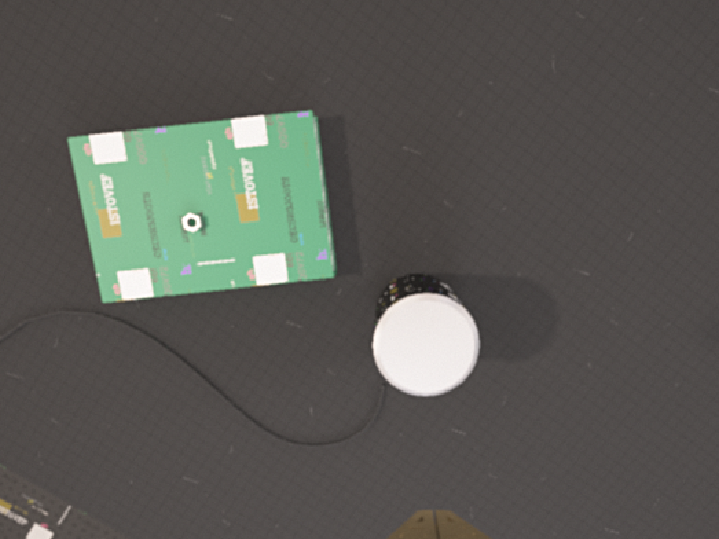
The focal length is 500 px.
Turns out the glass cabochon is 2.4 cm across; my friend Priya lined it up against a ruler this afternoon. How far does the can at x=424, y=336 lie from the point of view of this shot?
34 cm
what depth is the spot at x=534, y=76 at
42 cm
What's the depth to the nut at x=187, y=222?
42 cm
